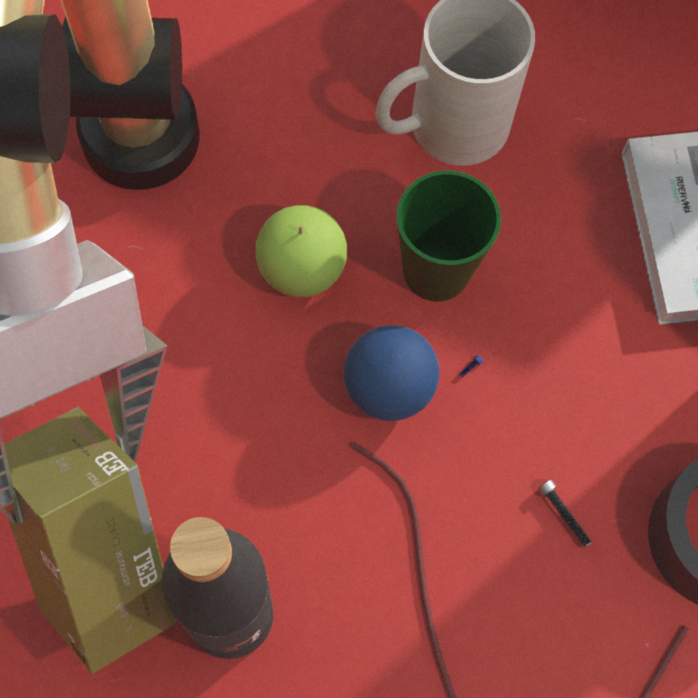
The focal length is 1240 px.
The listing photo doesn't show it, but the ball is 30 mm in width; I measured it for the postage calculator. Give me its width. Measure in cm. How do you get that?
True size = 3.0 cm, as given
So the width is 3.0 cm.
